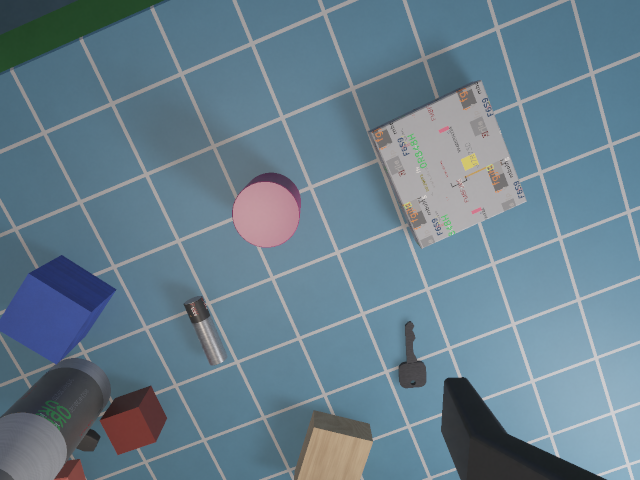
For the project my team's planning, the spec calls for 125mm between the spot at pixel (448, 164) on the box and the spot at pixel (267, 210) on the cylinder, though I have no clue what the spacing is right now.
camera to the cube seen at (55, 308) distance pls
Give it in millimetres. 329mm.
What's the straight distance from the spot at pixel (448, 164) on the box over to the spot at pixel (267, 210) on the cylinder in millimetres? 122mm.
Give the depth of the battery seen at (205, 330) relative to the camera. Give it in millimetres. 367mm.
